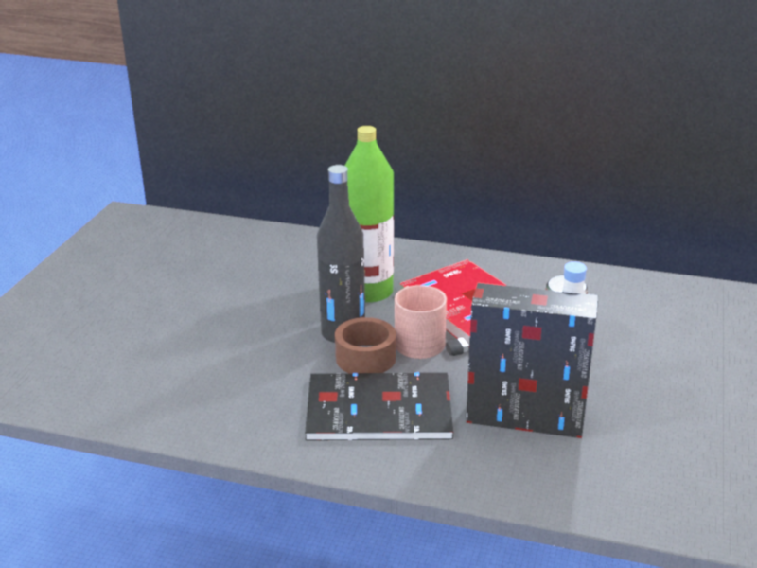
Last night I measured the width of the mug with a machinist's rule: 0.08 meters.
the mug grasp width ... 0.08 meters
